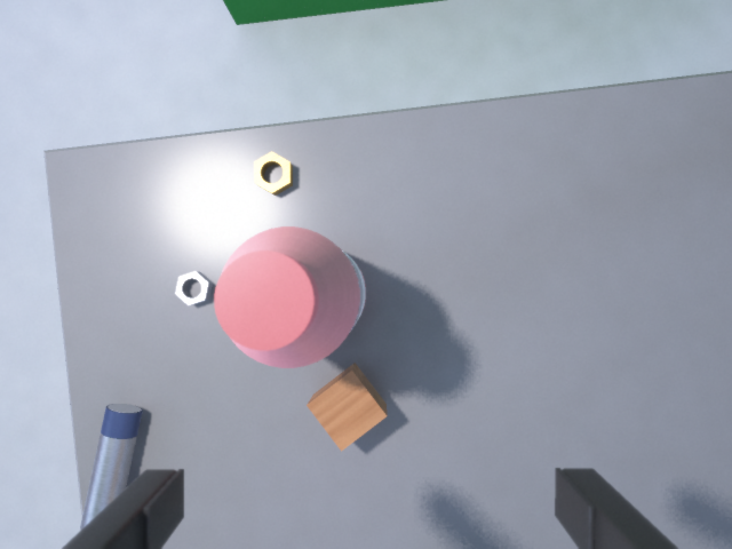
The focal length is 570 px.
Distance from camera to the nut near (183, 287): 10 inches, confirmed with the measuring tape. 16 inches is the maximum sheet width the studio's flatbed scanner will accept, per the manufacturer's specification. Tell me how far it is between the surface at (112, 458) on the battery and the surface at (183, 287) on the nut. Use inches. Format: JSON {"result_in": 3}
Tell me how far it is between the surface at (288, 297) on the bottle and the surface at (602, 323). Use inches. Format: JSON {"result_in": 6.6}
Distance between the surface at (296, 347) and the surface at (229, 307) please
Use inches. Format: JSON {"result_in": 1.1}
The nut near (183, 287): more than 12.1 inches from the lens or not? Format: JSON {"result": false}
